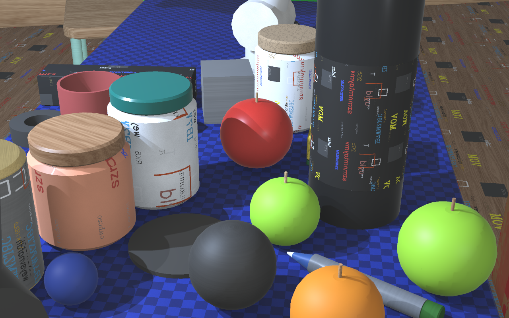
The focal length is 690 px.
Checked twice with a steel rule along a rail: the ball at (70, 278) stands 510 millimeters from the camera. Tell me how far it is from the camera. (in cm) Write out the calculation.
Distance from the camera ≈ 51.0 cm (your figure)
No estimate is needed, so the answer is 51.0 cm.
